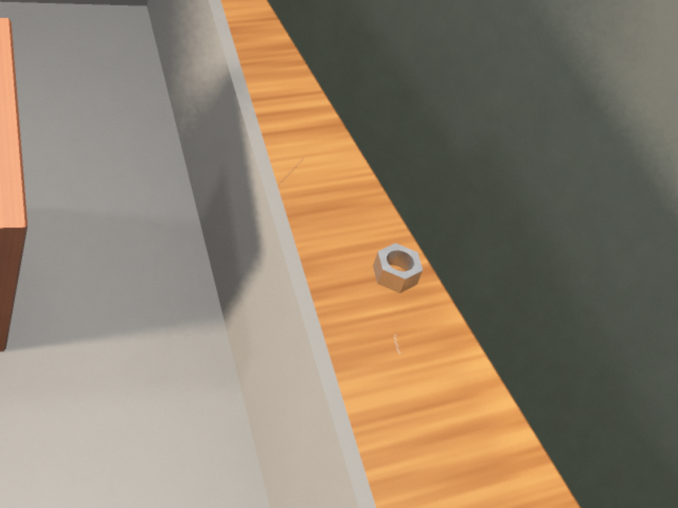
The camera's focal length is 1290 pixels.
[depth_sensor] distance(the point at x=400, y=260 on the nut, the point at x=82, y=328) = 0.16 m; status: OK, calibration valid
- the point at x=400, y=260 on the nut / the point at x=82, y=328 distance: 0.16 m
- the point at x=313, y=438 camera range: 0.46 m
